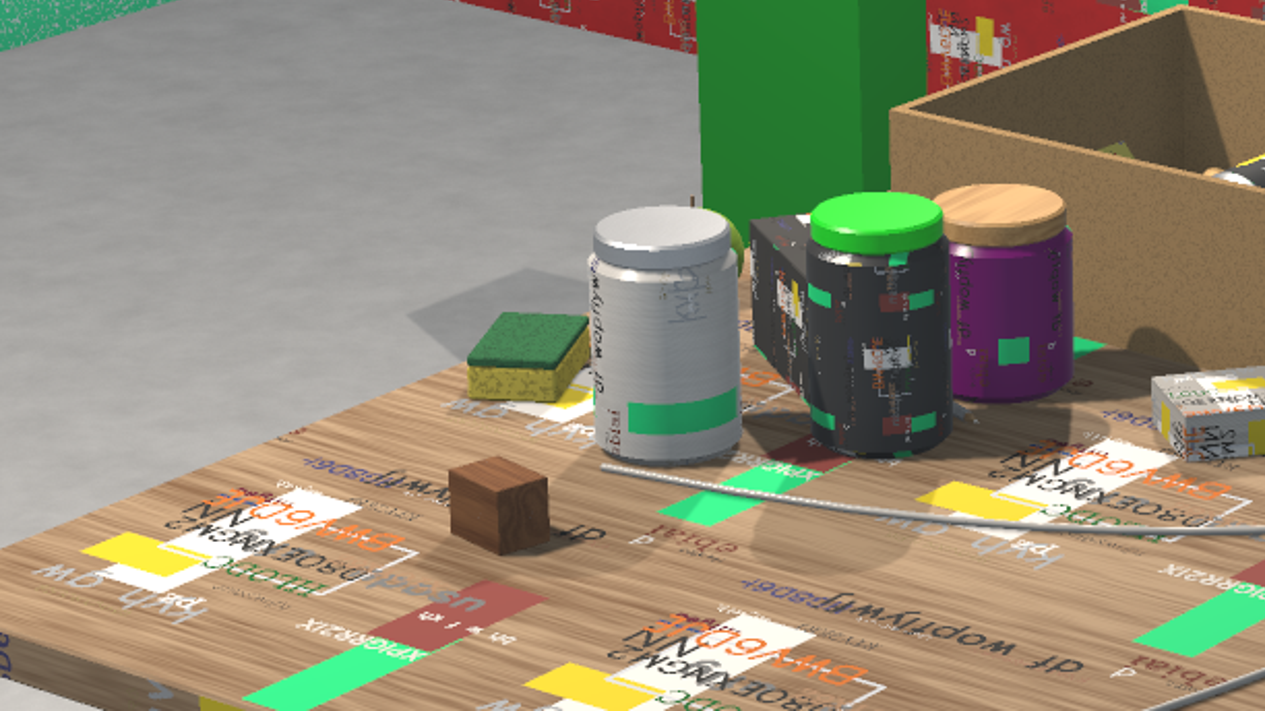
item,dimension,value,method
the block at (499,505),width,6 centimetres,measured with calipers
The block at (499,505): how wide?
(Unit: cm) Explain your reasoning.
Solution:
Actual size ~ 6.0 cm, as given
There's nothing to calculate: the width is 6.0 cm.
